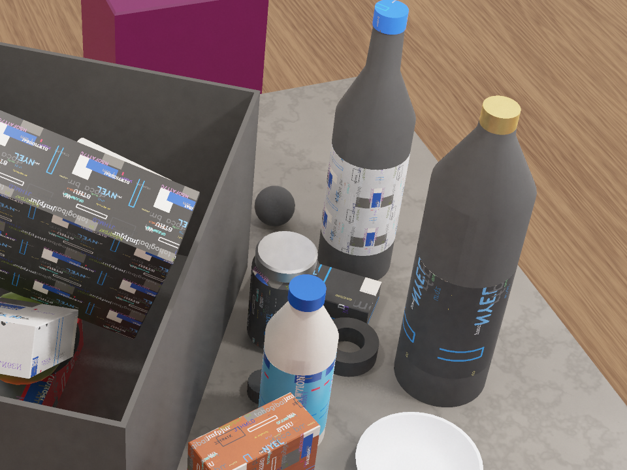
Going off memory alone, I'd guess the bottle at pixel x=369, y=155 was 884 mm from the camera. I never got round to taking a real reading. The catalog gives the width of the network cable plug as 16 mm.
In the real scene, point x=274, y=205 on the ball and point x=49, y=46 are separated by 1901 mm, point to point.
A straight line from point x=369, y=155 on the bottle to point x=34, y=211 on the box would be 374 mm long.
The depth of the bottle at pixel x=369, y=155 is 1146 mm.
